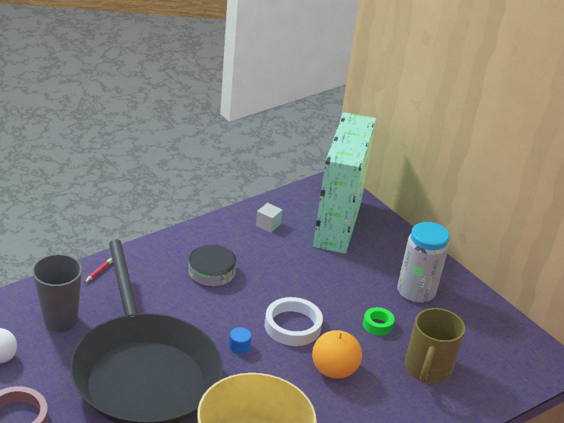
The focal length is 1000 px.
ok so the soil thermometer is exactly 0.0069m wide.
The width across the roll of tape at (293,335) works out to 0.1m.
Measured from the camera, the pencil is 1.8m away.
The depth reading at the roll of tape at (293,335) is 1.66m.
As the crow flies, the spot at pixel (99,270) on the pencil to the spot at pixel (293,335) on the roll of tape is 0.38m.
